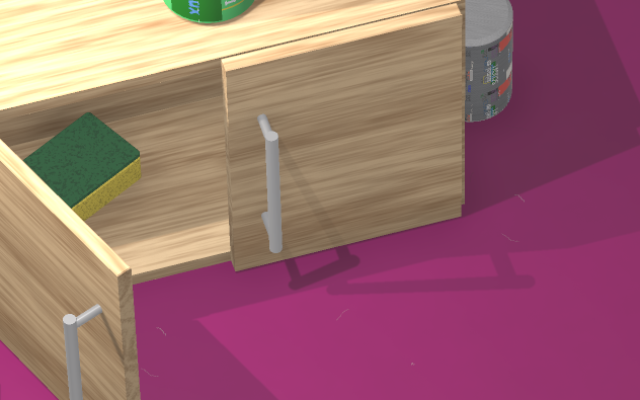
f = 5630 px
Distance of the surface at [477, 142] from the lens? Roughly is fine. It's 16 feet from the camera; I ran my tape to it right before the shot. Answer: 16 feet
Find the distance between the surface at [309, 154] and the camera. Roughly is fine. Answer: about 15 feet
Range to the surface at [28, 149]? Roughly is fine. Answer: about 16 feet
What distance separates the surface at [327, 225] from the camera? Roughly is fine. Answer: about 16 feet
